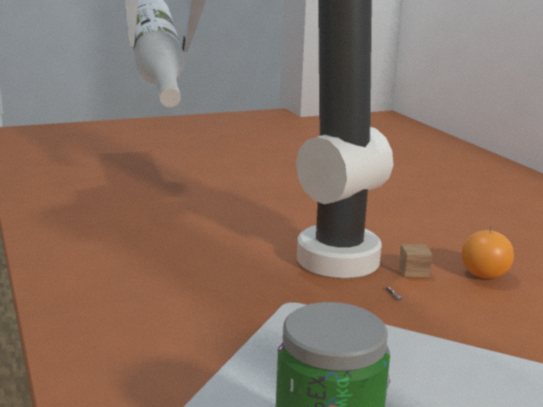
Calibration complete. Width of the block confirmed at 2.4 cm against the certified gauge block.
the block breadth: 2.4 cm
